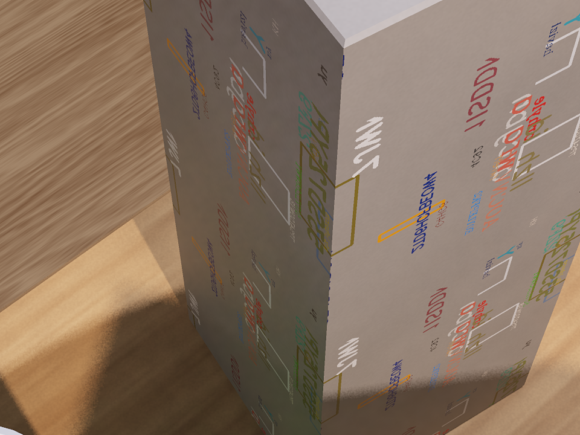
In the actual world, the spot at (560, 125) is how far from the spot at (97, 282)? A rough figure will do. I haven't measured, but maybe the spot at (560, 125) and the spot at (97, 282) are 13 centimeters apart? 20 centimeters
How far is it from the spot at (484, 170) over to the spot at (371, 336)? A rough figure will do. 5 centimeters
